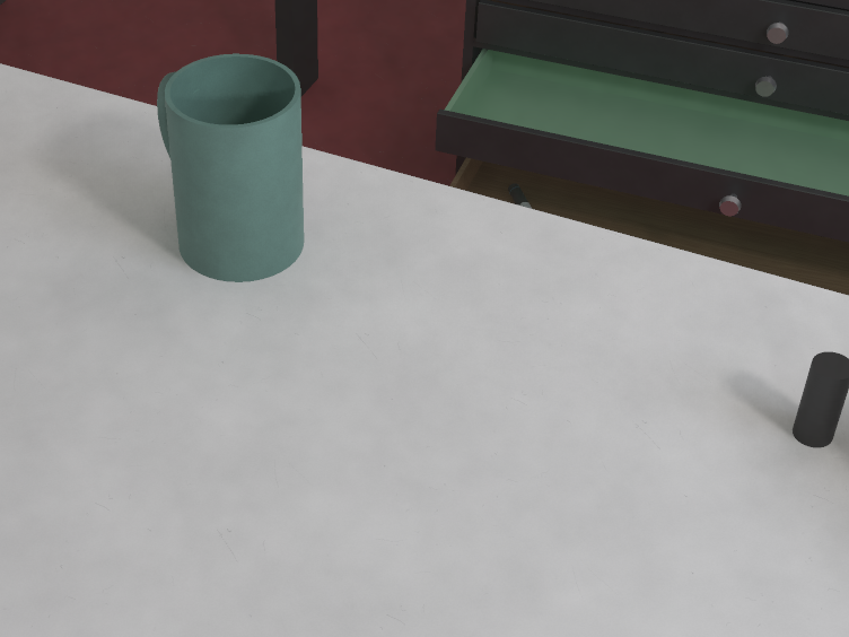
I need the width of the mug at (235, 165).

7.3 centimeters

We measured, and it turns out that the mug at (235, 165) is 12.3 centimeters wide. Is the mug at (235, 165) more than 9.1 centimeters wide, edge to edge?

yes

